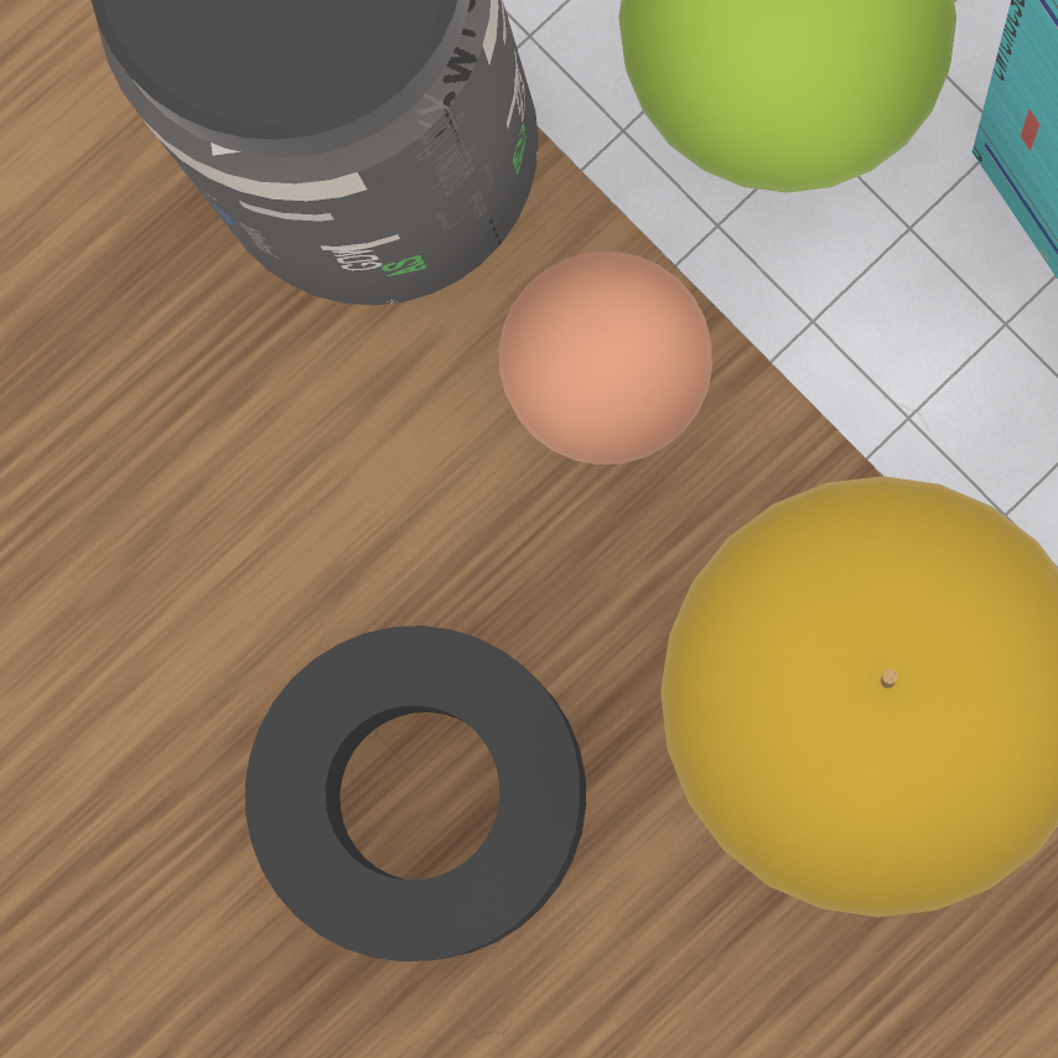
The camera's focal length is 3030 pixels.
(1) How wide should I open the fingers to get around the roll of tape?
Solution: 2.5 inches
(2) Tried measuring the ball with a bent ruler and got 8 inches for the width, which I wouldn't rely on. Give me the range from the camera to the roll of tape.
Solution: 21.9 inches
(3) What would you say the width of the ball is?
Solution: 1.5 inches
